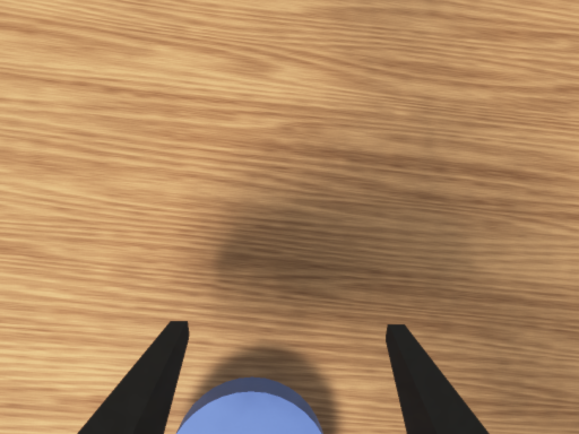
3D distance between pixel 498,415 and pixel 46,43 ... 0.279 m.
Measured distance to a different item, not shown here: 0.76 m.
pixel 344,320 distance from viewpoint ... 0.179 m.
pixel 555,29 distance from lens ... 0.203 m.
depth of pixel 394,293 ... 0.182 m.
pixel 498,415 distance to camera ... 0.179 m.
